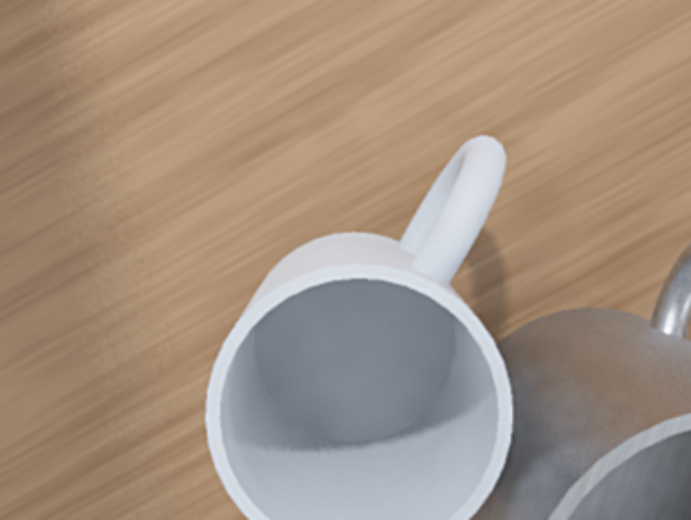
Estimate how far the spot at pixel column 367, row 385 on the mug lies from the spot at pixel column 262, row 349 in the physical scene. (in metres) 0.034 m.
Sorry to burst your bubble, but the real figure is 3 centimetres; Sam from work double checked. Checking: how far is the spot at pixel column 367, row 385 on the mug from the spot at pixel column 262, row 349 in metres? 0.03 m.
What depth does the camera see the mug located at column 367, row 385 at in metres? 0.248 m.
